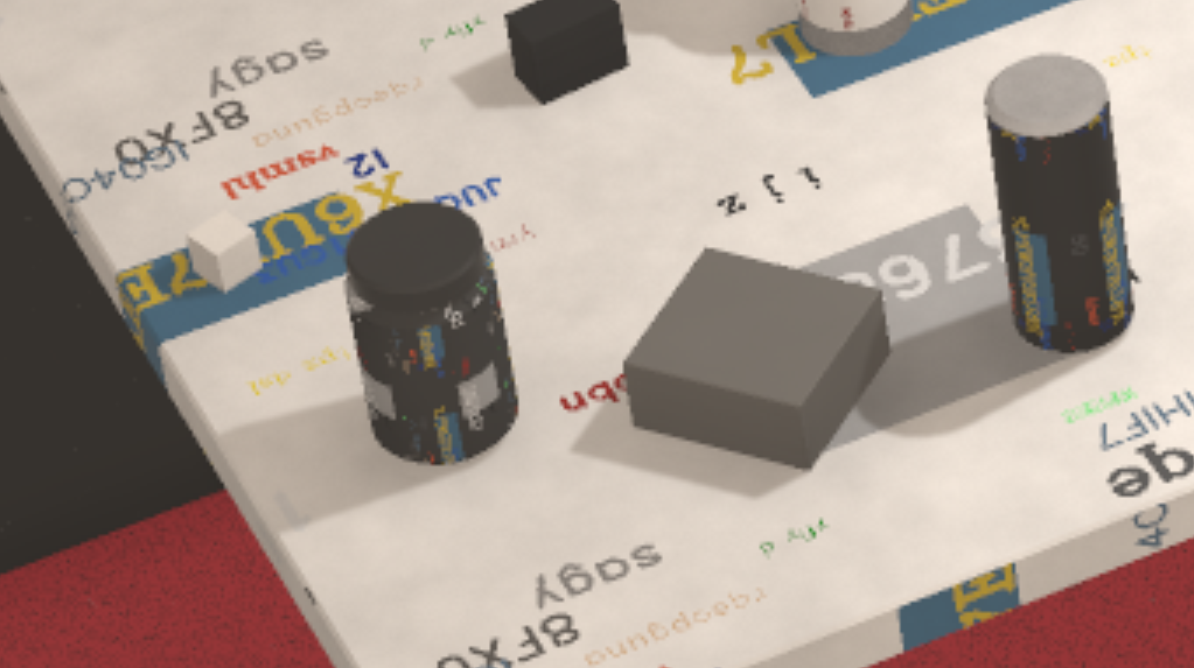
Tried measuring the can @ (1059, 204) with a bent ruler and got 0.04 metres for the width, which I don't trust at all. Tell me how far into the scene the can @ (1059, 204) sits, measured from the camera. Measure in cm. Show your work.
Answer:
Physical span ≈ 5.3 cm
Edges: (998, 211), (1120, 196)
Span in pixels = sqrt((1120 - 998)^2 + (211 - 196)^2) = 123 px
Focal length ≈ 8950 px
Distance from the camera = focal length * physical span / span in pixels = 8950 * 5.3 / 123 = 385.7 cm
